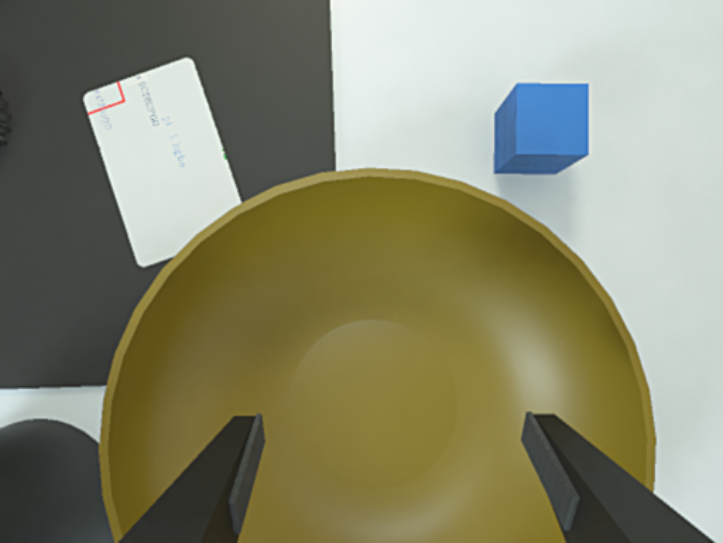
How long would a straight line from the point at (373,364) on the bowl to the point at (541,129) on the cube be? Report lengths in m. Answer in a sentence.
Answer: I'd say 0.119 m.
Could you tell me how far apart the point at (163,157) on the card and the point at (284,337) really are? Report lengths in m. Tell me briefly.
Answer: roughly 0.1 m
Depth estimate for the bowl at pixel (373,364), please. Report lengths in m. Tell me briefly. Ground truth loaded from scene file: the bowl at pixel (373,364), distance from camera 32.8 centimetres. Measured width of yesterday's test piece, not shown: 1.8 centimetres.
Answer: From what you told me, 0.328 m.
